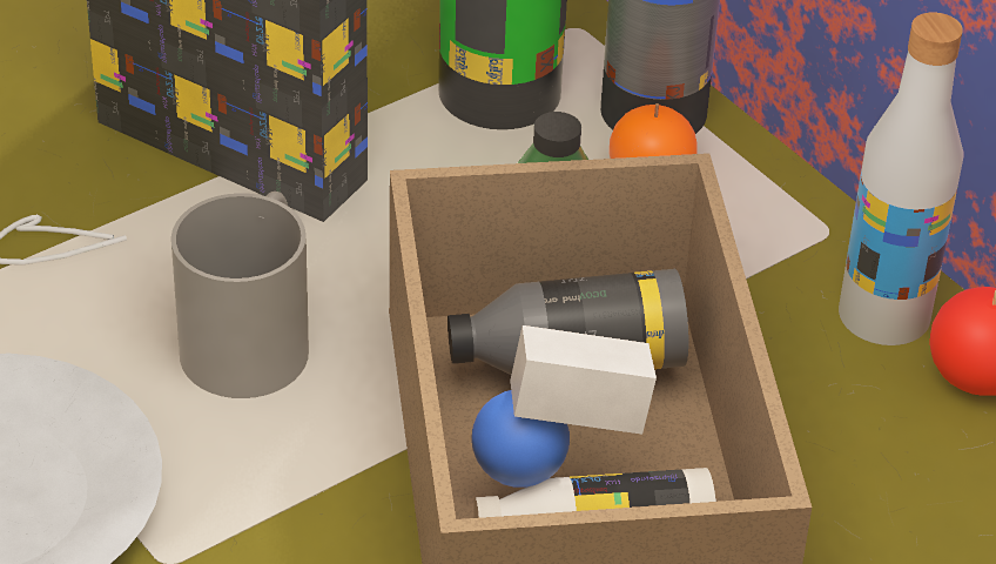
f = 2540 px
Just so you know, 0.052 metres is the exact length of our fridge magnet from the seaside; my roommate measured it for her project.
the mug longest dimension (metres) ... 0.13
